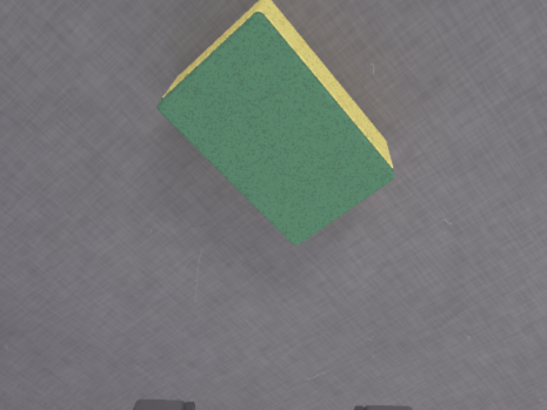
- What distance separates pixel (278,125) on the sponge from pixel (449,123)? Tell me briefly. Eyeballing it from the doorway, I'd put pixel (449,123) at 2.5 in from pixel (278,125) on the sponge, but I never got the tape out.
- Estimated: 3.4 in.
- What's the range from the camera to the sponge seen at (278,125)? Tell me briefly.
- About 8.8 in.
